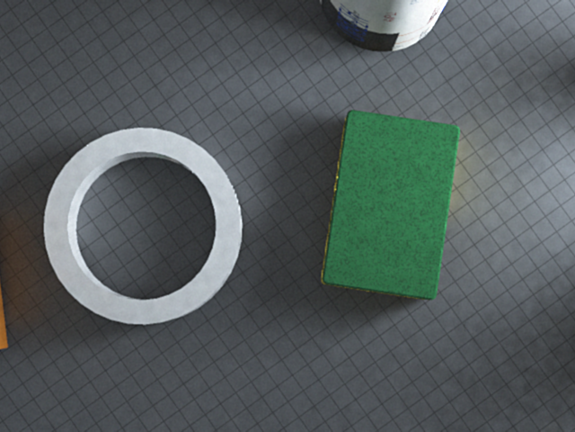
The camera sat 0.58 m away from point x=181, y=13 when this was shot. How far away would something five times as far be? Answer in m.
2.9 m.

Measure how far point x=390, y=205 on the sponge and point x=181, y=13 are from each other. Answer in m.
0.137 m.

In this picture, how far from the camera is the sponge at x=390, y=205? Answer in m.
0.546 m.

